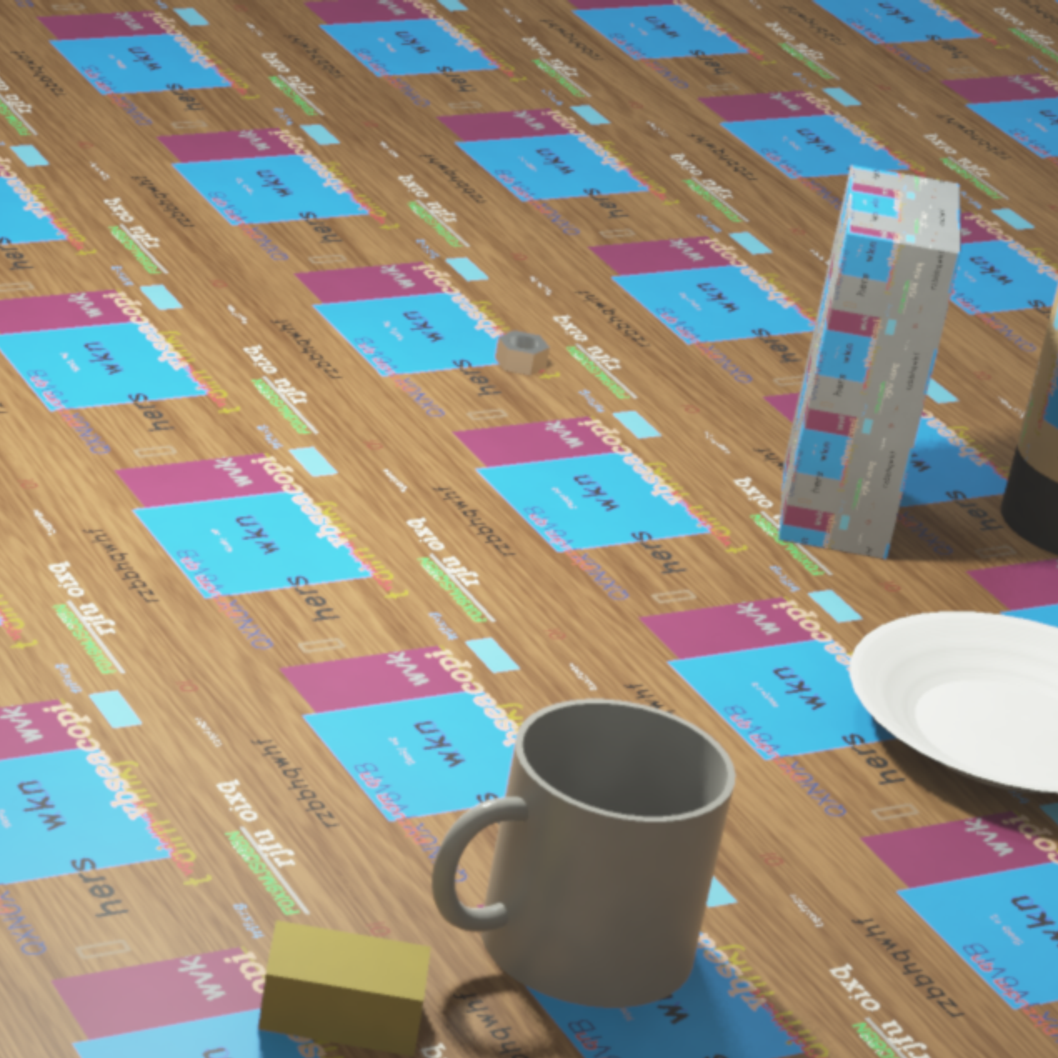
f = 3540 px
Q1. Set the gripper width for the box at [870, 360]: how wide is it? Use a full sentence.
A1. The box at [870, 360] measures 0.06 meters across.

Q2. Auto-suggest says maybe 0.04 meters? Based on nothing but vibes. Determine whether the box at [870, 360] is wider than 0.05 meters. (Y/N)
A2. Y

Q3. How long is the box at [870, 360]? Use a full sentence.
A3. The span of the box at [870, 360] along its longest direction is 0.2 meters.

